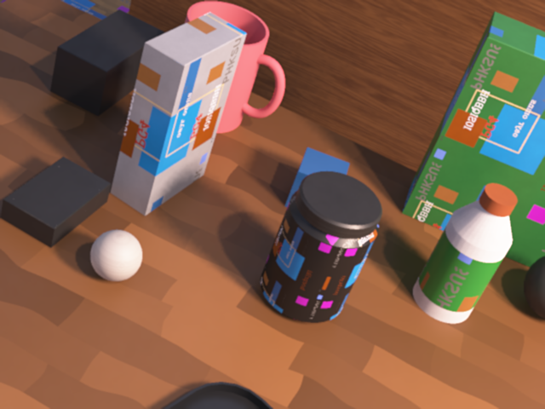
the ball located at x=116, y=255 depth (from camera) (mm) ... 762
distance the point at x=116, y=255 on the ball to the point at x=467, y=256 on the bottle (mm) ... 304
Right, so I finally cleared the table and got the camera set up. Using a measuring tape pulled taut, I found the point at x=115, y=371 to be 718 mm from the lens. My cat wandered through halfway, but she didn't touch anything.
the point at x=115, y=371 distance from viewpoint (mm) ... 718
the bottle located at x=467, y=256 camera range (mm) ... 822
